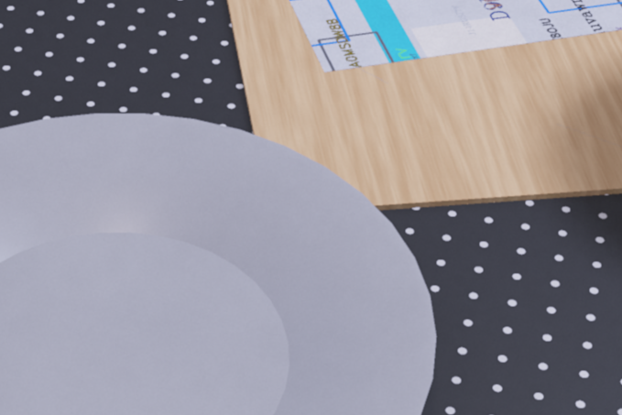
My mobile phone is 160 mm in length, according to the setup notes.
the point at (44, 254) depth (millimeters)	398
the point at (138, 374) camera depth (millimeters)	368
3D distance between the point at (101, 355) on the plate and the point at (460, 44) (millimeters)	175
